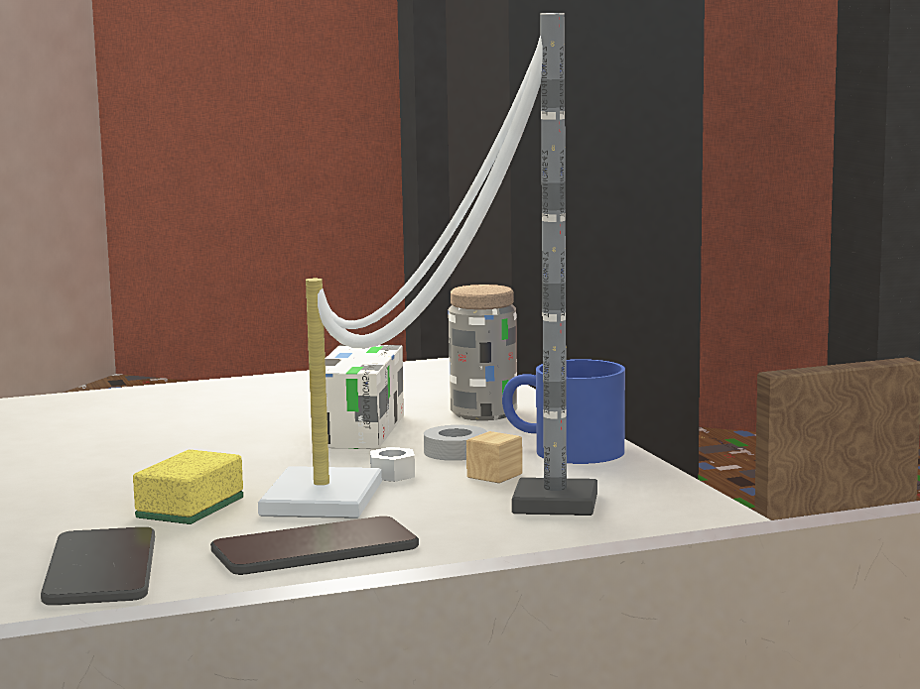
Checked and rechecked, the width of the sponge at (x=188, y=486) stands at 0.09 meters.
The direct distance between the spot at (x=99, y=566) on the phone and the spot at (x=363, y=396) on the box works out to 0.38 meters.
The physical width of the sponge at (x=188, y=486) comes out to 0.09 meters.
